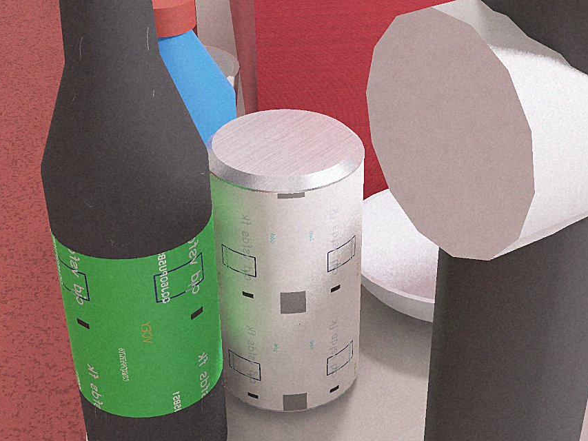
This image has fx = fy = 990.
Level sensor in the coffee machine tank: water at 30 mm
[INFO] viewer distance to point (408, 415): 440 mm
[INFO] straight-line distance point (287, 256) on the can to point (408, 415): 102 mm
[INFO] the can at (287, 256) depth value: 392 mm
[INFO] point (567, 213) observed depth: 248 mm
